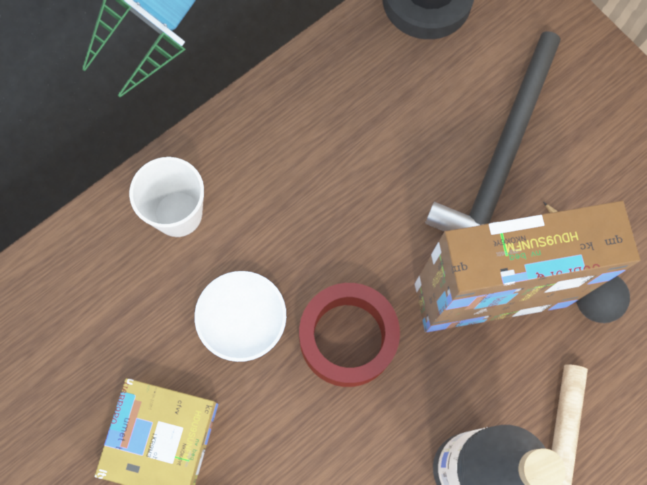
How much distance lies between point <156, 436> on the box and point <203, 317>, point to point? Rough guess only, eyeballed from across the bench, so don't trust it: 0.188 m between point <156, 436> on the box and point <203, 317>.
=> 0.138 m
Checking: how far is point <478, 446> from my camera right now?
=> 0.703 m
